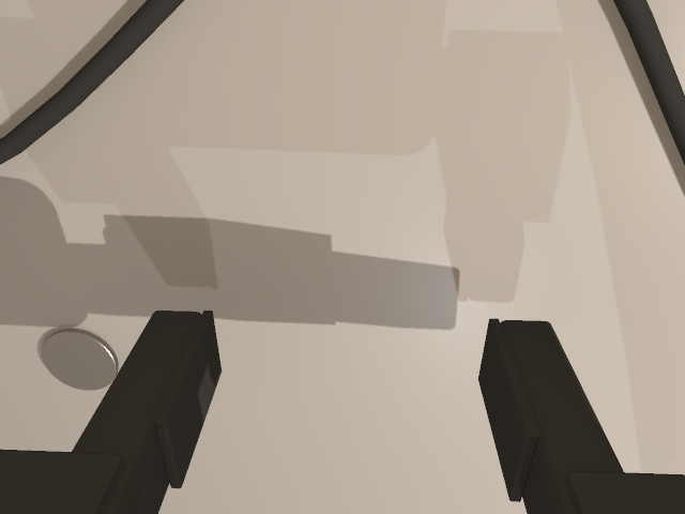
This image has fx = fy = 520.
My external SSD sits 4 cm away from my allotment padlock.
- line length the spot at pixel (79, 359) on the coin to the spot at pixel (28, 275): 3 cm
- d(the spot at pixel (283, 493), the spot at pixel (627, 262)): 13 cm
